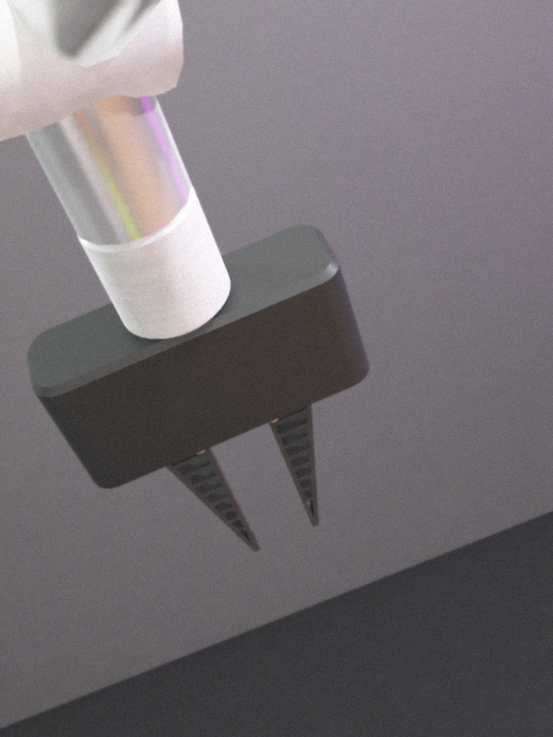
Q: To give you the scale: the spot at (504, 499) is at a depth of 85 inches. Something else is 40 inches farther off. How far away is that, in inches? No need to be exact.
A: 125
